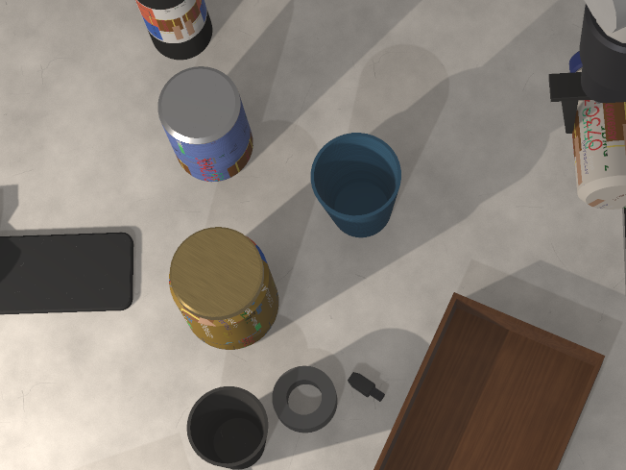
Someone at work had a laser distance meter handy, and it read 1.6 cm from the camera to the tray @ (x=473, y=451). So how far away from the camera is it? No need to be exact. I think there's been a mix-up: it looks like 1.6 m, not 1.6 cm.
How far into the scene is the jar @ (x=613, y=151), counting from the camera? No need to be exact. 1.3 m.
